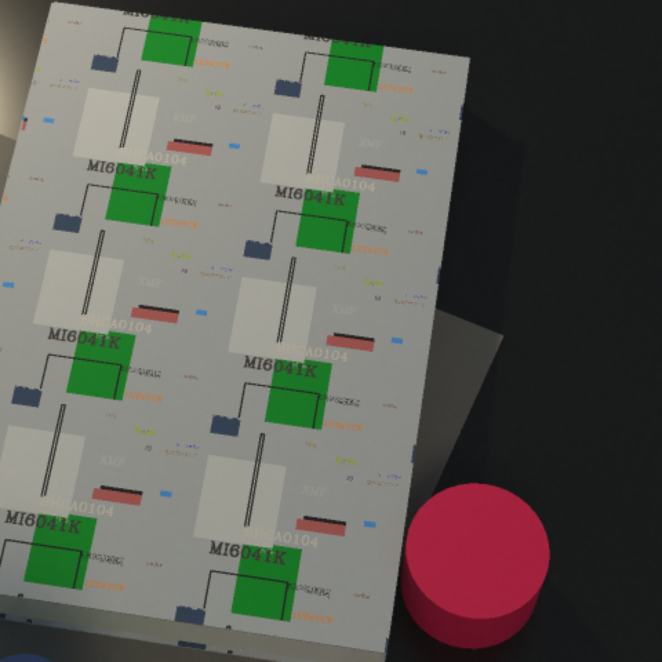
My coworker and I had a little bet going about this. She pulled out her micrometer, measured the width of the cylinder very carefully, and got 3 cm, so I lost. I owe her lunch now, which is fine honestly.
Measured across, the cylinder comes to 3 cm.
